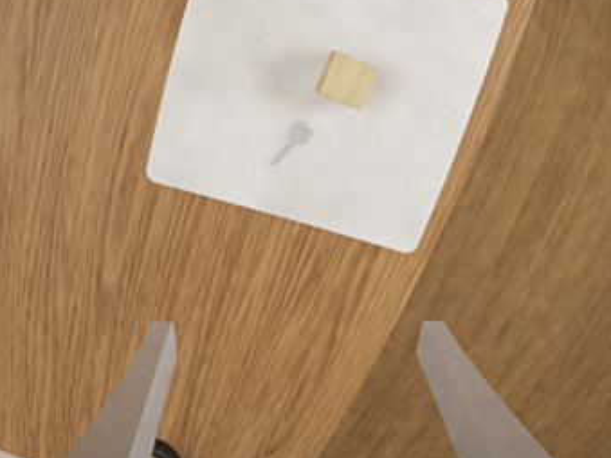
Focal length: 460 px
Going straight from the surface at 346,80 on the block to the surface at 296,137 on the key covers 7.3 cm.
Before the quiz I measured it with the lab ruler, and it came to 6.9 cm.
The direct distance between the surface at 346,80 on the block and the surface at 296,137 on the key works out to 6.9 cm.
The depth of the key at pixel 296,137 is 37.4 cm.
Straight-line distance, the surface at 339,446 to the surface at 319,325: 115.7 cm.
